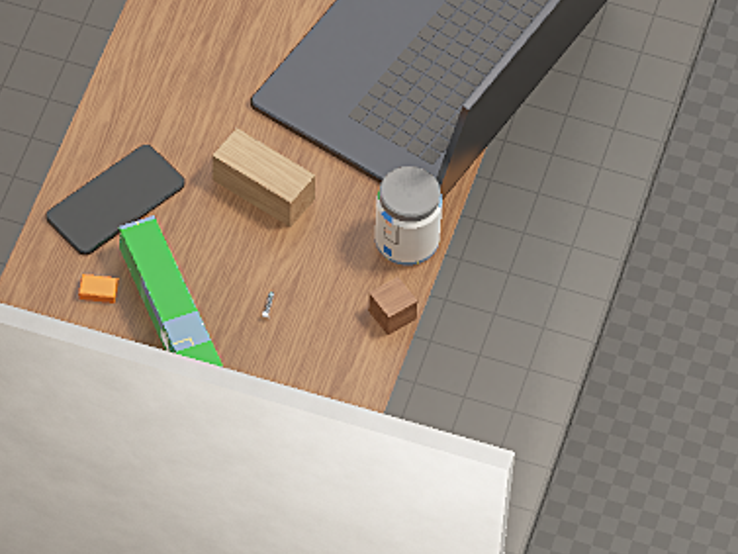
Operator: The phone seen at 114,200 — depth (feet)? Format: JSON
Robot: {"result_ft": 14.4}
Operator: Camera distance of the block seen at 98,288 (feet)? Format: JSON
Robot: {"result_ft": 14.2}
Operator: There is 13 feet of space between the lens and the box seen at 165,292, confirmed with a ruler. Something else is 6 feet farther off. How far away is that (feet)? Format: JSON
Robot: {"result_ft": 19}
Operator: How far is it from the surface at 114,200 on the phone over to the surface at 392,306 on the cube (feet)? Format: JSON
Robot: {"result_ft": 1}
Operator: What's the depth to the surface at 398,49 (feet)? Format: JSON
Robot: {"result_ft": 13.7}
